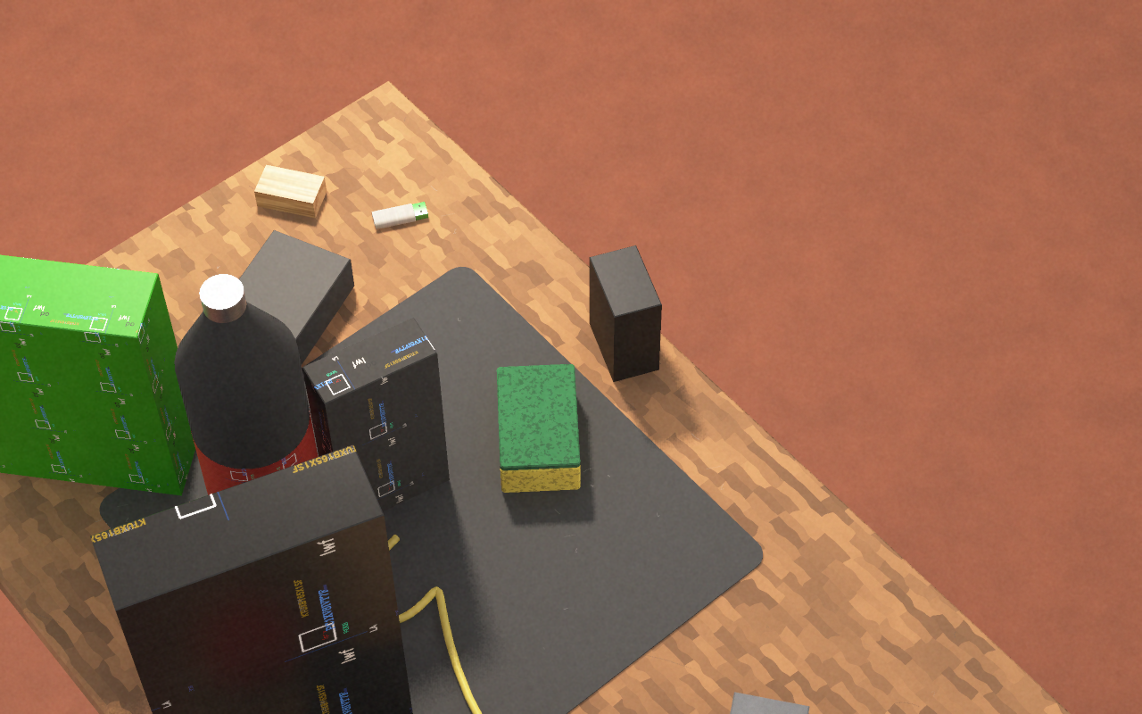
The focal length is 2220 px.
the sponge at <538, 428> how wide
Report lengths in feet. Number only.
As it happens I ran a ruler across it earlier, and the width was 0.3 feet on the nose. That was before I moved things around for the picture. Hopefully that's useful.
0.3
